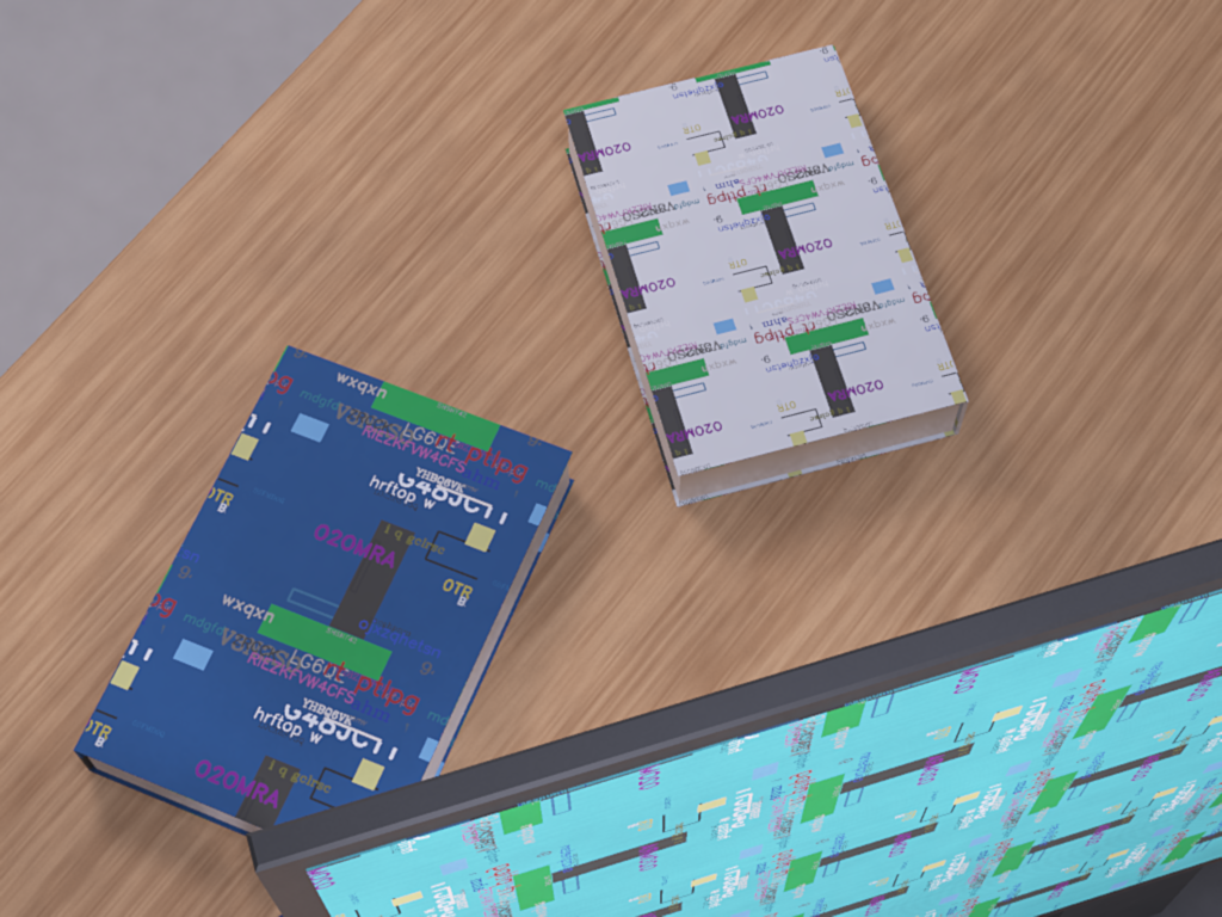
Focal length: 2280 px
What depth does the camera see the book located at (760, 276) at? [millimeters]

994

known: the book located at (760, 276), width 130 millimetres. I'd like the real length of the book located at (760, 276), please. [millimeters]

190

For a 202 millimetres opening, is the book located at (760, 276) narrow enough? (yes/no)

Yes

